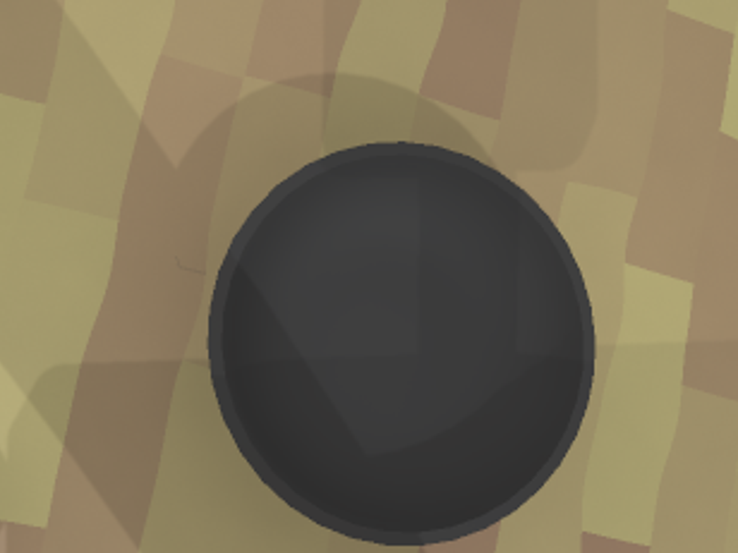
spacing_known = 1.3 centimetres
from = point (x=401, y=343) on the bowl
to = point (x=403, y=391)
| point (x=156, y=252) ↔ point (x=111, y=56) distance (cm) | 5.2 |
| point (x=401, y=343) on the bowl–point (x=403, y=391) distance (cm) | 1.3 |
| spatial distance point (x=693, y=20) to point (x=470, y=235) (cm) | 10.6 |
